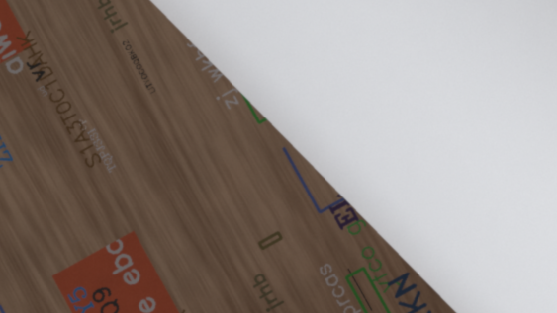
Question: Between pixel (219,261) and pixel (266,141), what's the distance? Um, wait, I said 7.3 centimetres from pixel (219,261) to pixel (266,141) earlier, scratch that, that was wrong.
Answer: 9.3 centimetres

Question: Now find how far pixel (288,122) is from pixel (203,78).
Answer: 123.6 centimetres

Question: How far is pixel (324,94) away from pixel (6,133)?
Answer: 126.6 centimetres

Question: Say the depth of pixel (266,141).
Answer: 149.6 centimetres

